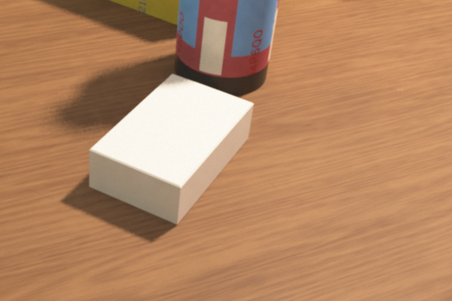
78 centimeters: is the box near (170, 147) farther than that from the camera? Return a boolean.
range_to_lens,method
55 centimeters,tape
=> false
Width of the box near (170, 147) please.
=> 8 centimeters wide.
